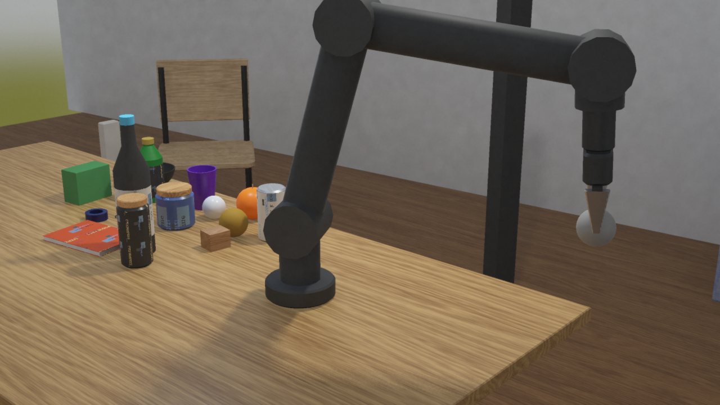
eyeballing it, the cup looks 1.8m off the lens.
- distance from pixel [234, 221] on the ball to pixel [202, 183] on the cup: 0.23m
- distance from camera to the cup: 2.06m
